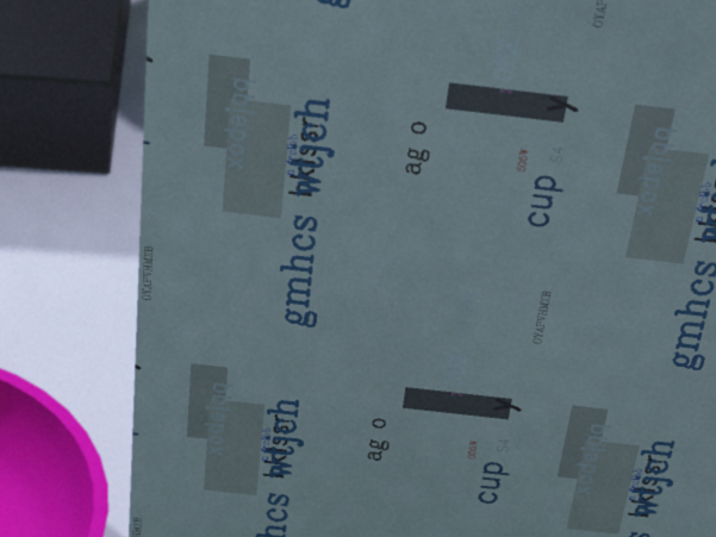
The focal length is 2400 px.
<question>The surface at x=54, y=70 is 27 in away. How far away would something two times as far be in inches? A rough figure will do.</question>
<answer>That comes to 54 in.</answer>
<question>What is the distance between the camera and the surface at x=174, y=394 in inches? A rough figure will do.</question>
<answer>Measured from the camera, the surface at x=174, y=394 is 17 in away.</answer>
